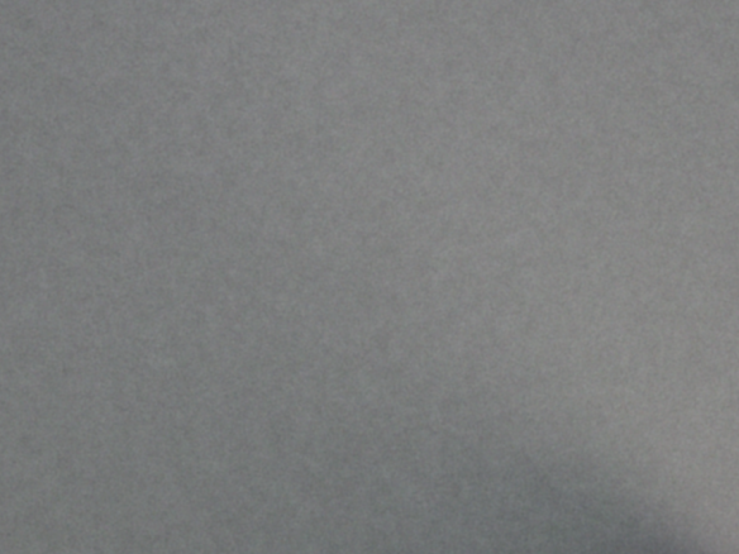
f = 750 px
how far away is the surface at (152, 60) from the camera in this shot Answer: roughly 186 millimetres
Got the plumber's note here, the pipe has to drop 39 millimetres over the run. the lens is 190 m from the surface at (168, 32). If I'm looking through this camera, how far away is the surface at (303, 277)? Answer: roughly 175 millimetres
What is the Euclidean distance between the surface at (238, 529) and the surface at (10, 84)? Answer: roughly 126 millimetres
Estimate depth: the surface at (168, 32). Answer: That 190 m doesn't fit this picture. I'd estimate 187 millimetres.
